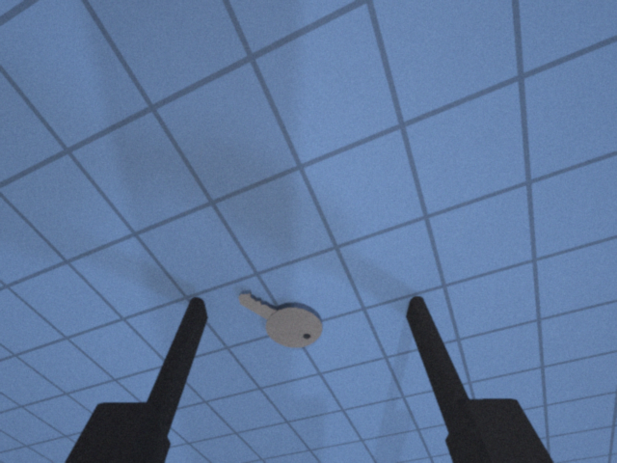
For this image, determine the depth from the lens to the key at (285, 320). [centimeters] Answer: 15 cm
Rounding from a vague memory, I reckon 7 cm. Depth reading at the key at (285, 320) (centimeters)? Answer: 15 cm
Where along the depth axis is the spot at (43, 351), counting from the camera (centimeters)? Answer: 17 cm
